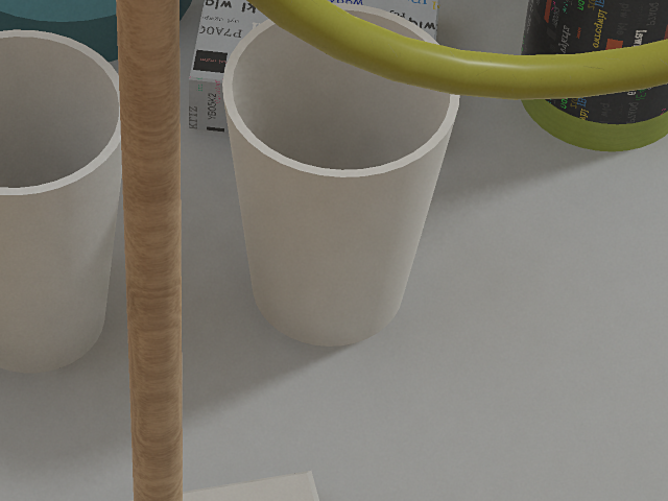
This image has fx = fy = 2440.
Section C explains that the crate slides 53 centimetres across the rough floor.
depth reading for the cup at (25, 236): 75.1 centimetres
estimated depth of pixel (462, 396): 82.1 centimetres
